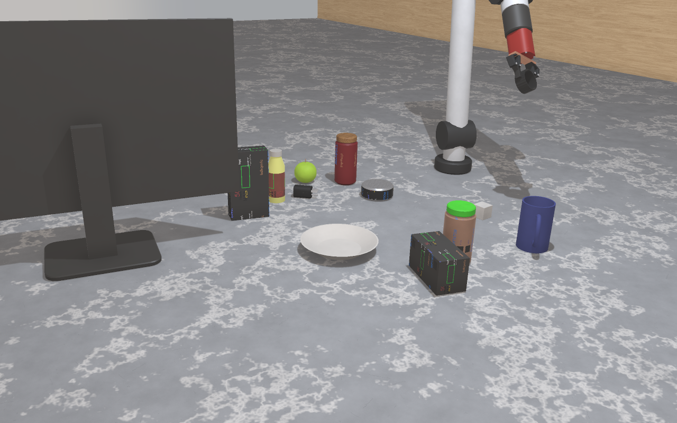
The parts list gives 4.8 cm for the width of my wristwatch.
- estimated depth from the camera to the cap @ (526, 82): 145.3 cm.
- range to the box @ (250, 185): 146.7 cm.
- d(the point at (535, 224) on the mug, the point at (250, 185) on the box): 64.6 cm.
